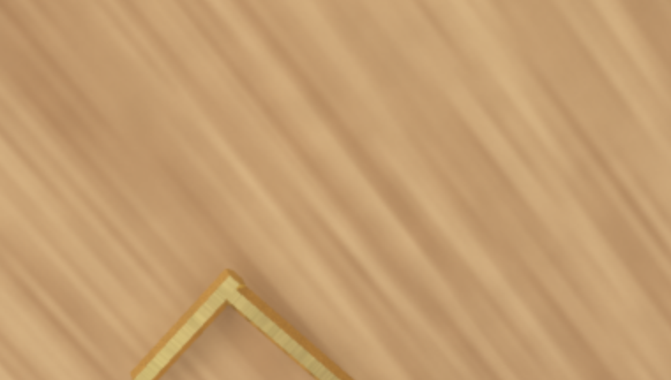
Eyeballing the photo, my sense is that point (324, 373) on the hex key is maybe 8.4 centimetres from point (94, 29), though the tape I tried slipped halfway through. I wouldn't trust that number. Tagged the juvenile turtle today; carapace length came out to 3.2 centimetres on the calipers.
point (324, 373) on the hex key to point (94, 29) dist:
6.7 centimetres.
